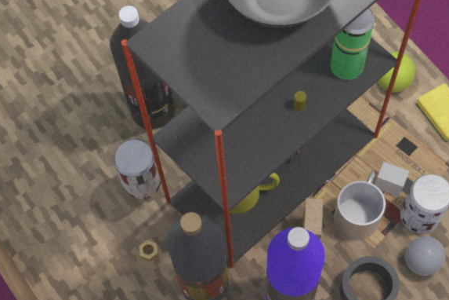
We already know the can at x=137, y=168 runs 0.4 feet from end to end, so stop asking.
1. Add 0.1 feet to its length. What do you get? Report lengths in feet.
0.5 feet
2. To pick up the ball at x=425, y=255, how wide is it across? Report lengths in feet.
about 0.2 feet
